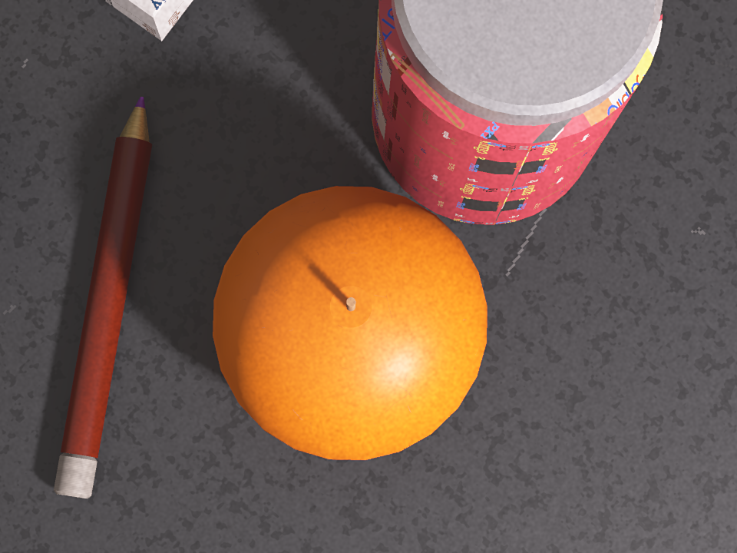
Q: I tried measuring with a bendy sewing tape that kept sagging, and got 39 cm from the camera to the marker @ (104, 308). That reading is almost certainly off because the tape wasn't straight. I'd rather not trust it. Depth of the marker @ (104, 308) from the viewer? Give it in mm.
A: 571
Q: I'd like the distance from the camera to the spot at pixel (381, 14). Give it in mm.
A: 468
